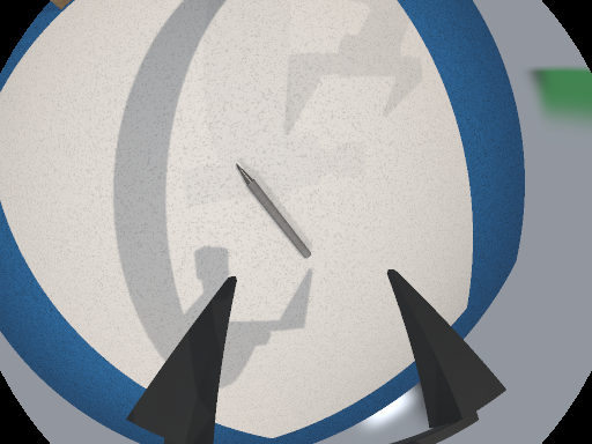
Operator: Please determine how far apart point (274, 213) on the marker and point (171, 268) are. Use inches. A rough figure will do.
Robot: 6 inches
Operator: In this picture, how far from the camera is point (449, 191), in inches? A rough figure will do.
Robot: 13 inches
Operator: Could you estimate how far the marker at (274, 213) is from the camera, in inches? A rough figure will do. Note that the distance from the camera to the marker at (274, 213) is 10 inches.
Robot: 10 inches
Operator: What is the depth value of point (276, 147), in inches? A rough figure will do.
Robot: 10 inches
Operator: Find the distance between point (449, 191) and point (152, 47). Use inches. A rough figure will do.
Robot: 23 inches
